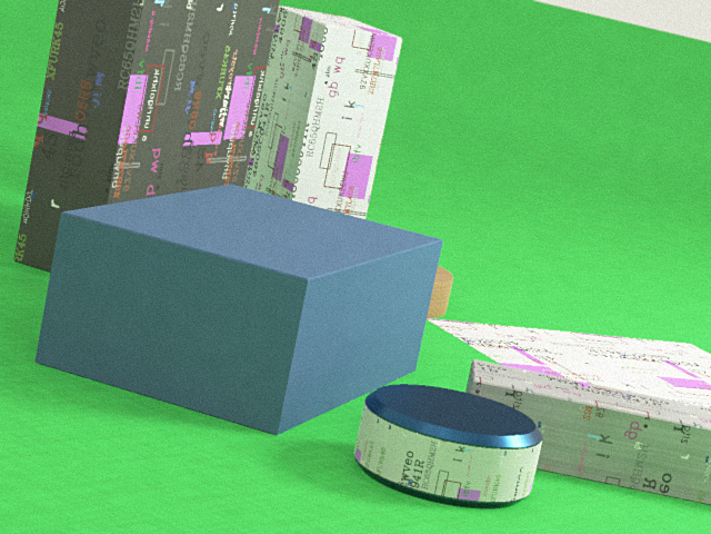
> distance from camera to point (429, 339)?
1276 millimeters.
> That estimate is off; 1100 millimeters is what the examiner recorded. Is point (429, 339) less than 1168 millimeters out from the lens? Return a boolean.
True
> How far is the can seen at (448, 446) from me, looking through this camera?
801 millimeters.
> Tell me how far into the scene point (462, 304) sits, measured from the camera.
1215 millimeters.
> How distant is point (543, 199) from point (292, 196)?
547 millimeters.
